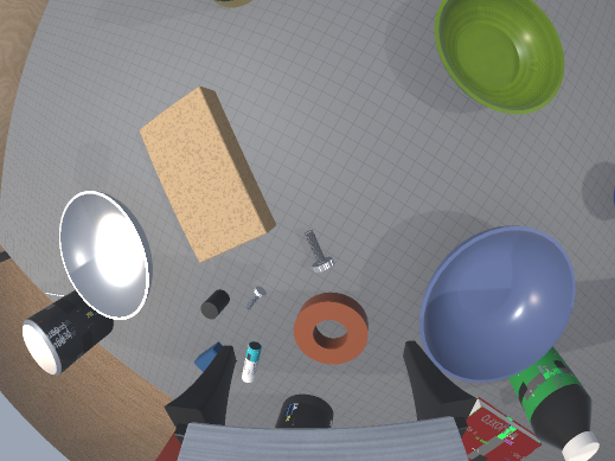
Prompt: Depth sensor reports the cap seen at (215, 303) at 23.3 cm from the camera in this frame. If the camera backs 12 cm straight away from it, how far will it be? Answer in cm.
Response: 35.3 cm

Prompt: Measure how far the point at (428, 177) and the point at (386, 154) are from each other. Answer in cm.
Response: 3.2 cm

